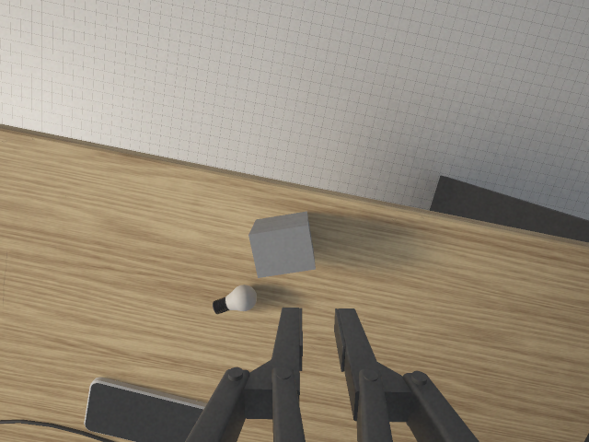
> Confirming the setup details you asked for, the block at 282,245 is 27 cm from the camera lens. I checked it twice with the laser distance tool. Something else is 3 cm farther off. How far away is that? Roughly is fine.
30 cm
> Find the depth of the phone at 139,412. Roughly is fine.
37 cm
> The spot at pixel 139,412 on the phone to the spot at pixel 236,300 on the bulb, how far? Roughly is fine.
19 cm
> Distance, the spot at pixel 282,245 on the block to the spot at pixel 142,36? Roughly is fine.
88 cm
